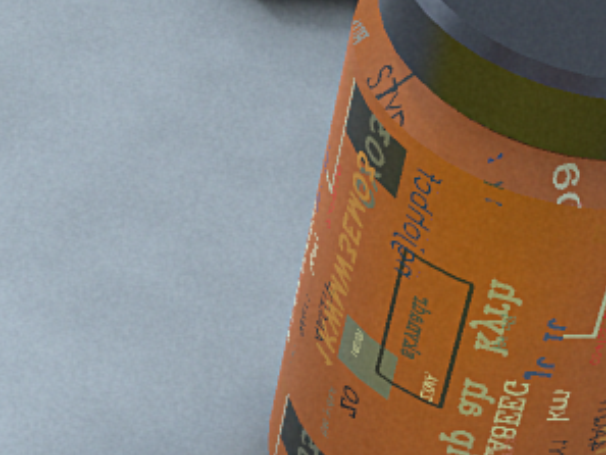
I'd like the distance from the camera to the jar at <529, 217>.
The depth is 44.8 cm.
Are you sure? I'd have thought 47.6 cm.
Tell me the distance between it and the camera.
Its depth is about 44.8 cm.
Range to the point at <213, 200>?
Approximately 57.6 cm.
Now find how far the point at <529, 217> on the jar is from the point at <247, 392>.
It comes to 10.6 cm.
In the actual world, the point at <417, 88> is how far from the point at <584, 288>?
About 3.8 cm, straight-line.
